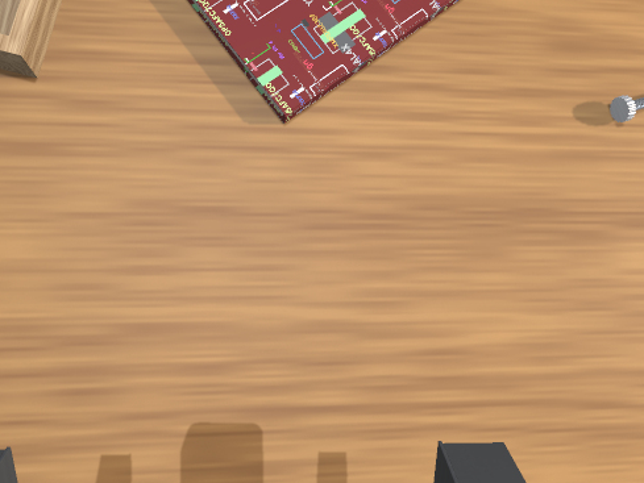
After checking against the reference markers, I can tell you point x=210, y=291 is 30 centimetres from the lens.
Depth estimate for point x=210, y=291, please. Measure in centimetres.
30 centimetres
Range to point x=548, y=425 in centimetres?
32.1 centimetres
